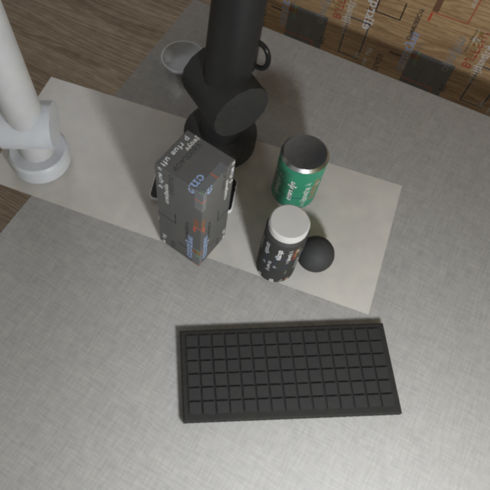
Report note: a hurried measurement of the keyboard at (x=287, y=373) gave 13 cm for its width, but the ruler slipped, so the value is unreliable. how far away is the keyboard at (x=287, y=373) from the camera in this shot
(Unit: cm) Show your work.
Real span ≈ 13.1 cm
Endpoints: (288, 326), (292, 419)
Span in pixels = √((292 - 288)² + (419 - 326)²) = 93 px
Focal length ≈ 560 px
Distance from the camera = focal length · real span / span in pixels = 560 · 13.1 / 93 = 78.9 cm
